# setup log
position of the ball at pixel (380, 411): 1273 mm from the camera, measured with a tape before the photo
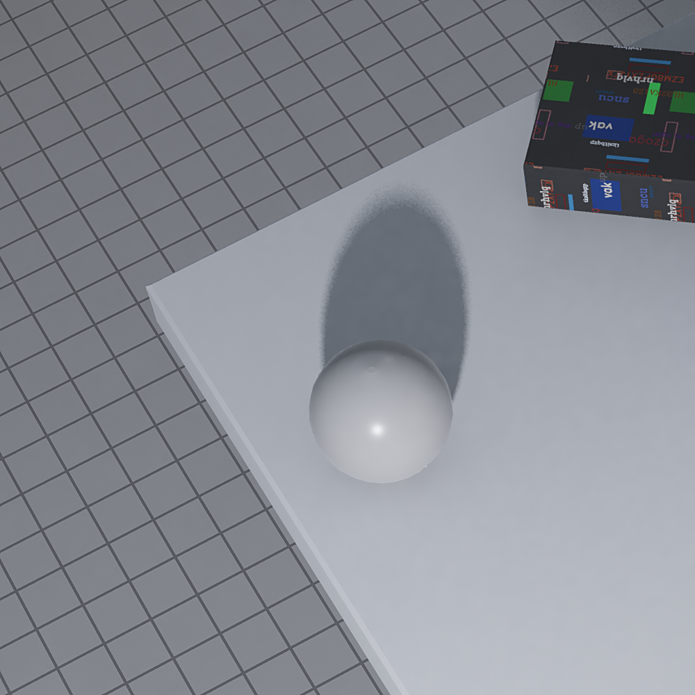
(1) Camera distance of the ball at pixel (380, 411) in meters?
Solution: 1.273
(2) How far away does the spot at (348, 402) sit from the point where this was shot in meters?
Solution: 1.277
